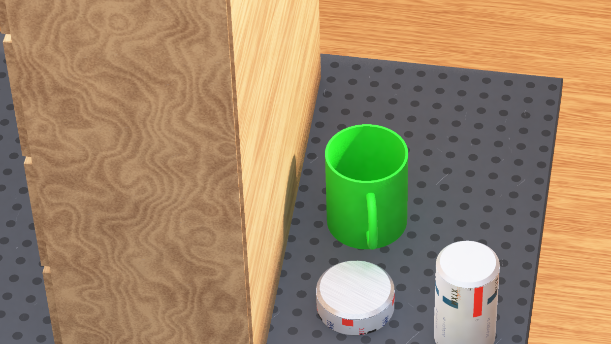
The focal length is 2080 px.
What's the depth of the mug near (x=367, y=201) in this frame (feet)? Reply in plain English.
Roughly 7.4 feet.

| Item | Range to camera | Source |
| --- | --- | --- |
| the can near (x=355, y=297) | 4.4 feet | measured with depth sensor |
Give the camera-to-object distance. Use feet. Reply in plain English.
4.4 feet, going by the figure you gave.

